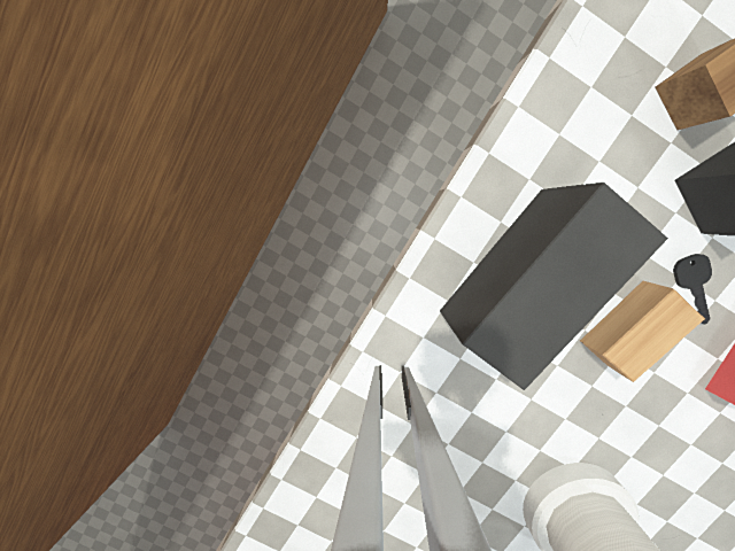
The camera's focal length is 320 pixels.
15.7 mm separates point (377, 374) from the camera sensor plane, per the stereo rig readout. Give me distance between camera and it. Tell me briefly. Roughly 15.7 cm. The 15.7 mm figure must have the wrong number or unit.
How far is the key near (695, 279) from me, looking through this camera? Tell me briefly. It's roughly 24.8 cm from the lens.
